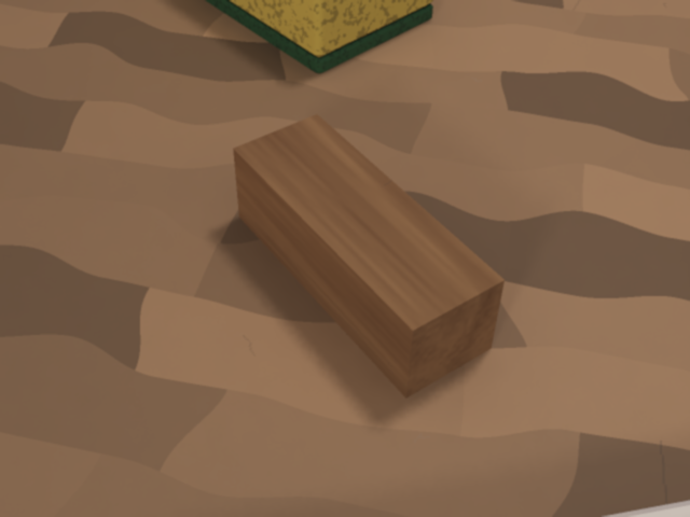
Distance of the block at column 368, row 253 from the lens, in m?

0.223 m

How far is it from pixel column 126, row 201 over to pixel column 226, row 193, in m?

0.029 m

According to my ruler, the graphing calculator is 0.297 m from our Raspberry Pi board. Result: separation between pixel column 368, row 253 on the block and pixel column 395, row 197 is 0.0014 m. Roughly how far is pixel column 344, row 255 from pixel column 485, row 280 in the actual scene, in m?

0.034 m

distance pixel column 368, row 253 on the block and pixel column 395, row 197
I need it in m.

It looks closer to 0.021 m, so I'd double-check that 0.0014 m.

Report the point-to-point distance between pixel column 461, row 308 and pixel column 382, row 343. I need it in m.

0.022 m

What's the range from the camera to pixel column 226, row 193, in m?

0.275 m

